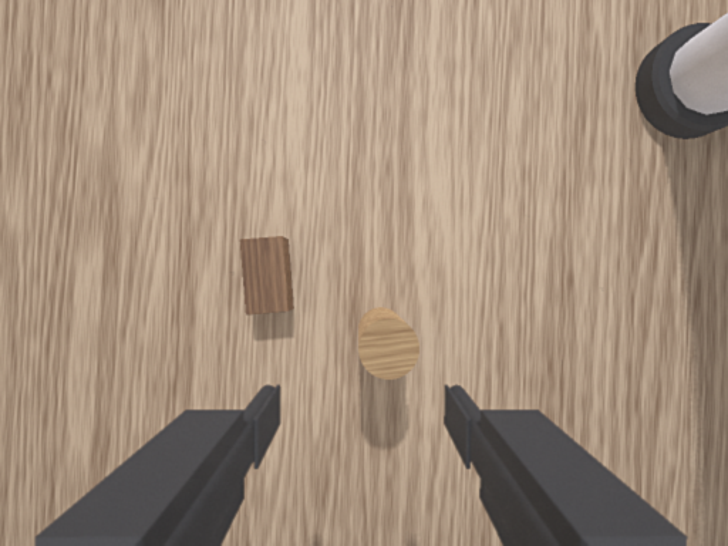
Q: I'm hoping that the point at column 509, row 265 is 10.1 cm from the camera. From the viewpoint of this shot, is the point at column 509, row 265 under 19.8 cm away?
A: No
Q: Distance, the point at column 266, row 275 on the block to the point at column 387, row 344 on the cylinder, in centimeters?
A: 11.2
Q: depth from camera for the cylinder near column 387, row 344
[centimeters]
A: 21.2
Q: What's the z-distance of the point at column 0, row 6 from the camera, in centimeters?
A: 28.4
